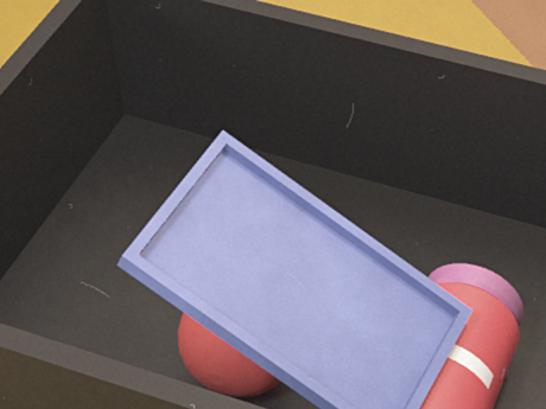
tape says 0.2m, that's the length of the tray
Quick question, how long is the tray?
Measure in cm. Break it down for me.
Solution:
Real size ≈ 20.0 cm (your figure)
Answer: 20.0 cm
